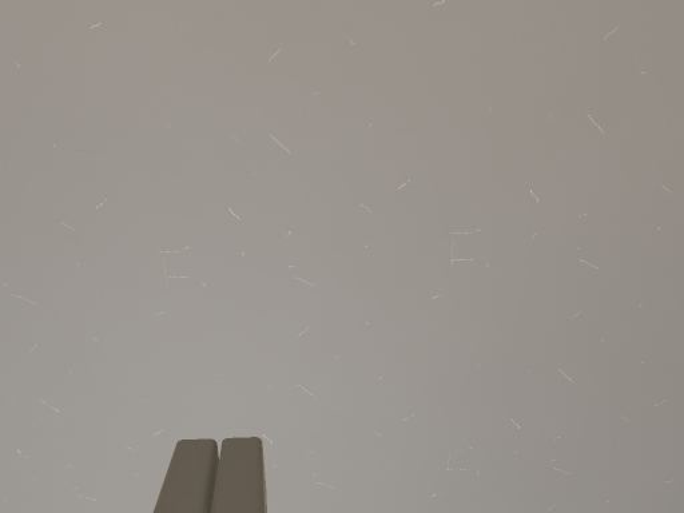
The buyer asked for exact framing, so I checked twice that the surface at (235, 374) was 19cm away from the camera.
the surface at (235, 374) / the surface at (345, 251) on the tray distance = 5cm.
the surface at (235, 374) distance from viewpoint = 19cm.
